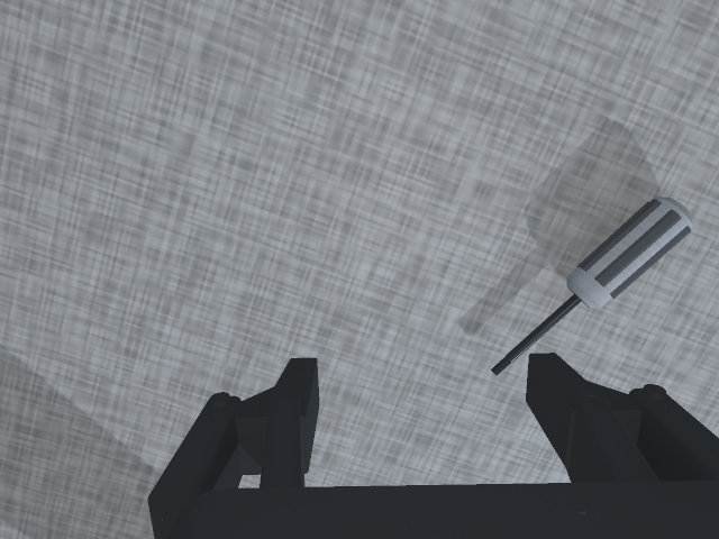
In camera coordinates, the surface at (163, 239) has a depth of 24 centimeters.
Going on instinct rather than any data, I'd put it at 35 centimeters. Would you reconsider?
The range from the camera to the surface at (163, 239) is 24 centimeters.
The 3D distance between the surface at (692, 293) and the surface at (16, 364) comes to 34 centimeters.
